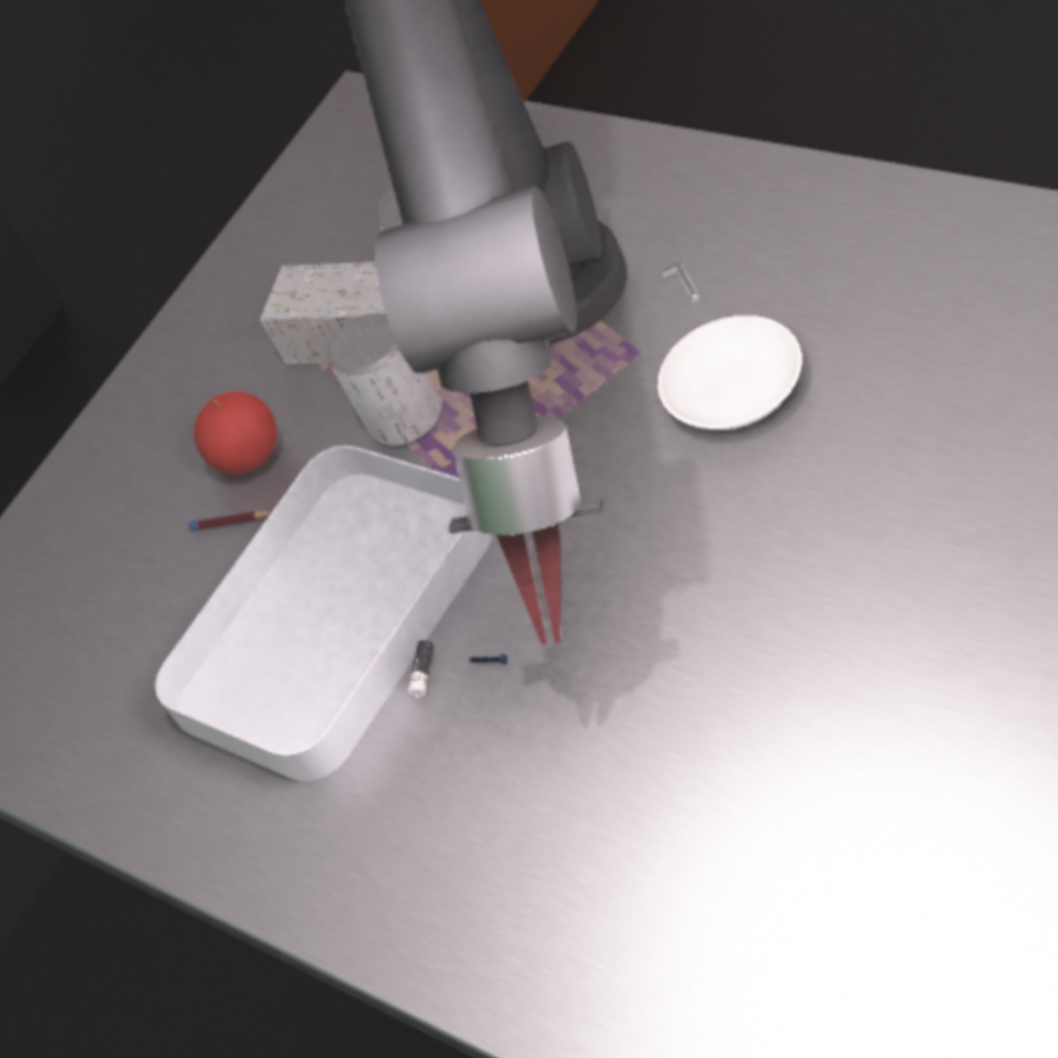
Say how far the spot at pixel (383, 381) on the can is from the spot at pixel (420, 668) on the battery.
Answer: about 0.9ft
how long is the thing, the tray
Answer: about 1ft
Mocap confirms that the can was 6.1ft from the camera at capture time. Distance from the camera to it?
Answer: 6.1ft
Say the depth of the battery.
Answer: about 5.7ft
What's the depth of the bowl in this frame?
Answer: about 6ft
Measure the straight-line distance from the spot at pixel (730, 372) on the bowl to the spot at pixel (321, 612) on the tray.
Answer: about 1.3ft
